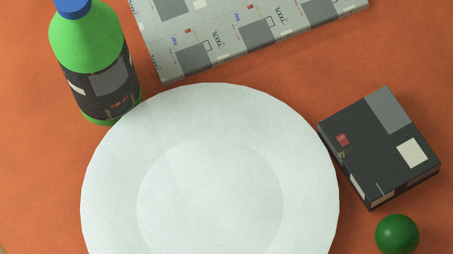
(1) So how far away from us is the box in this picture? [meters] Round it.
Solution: 1.09
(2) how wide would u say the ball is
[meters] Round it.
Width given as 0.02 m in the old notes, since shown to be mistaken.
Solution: 0.04
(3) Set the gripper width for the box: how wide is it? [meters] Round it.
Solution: 0.08
